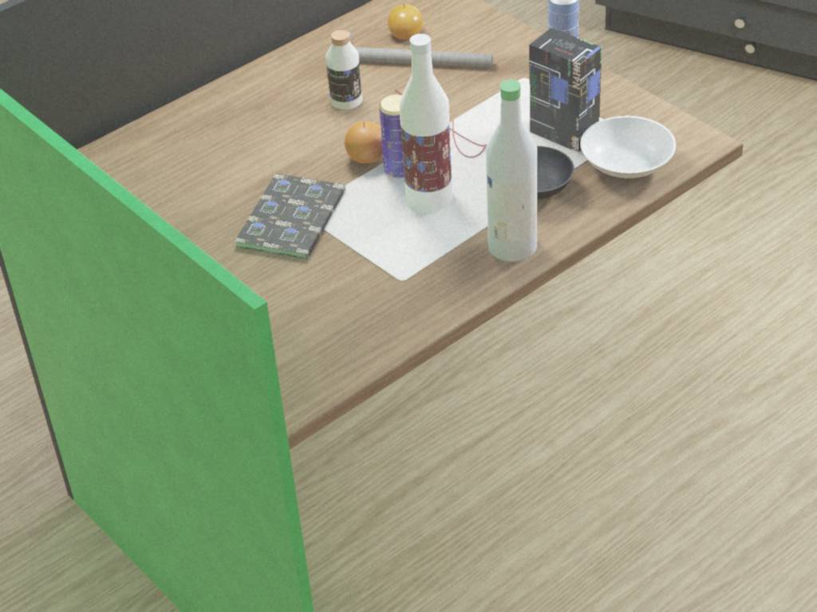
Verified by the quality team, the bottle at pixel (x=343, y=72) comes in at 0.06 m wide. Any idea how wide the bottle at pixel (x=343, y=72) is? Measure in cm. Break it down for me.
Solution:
Actual size = 6.0 cm (from the question)
There's nothing to calculate: the width is 6.0 cm.
